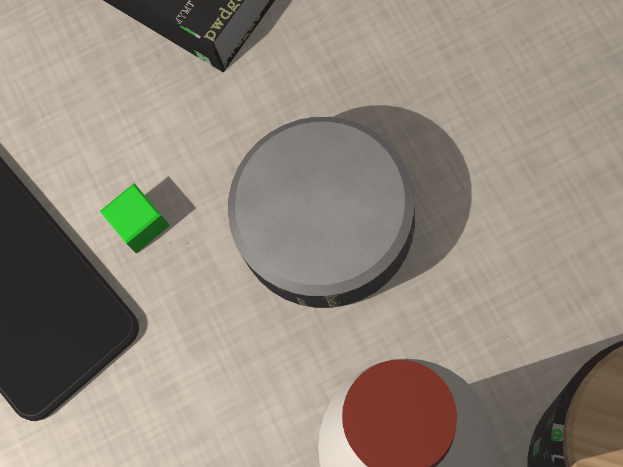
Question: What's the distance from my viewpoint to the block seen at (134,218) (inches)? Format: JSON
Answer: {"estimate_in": 21.7}

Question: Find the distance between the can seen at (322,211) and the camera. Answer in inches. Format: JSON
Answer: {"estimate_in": 20.8}

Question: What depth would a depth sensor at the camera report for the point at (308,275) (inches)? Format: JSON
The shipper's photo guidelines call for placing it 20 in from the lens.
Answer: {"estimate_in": 20.6}

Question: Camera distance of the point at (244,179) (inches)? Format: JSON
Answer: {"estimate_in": 21.1}

